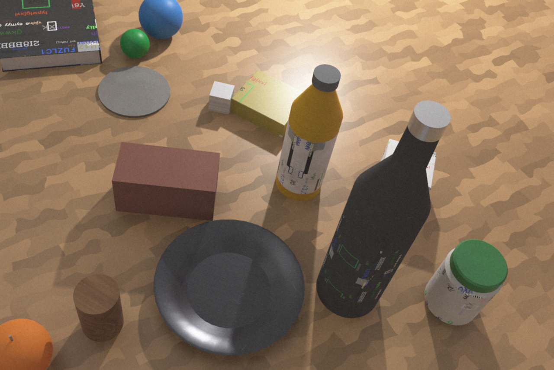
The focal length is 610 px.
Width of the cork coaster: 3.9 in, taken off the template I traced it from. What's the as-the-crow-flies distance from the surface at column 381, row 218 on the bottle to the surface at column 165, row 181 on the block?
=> Around 11 in.
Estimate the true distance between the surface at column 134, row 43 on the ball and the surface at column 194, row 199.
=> Around 12 in.
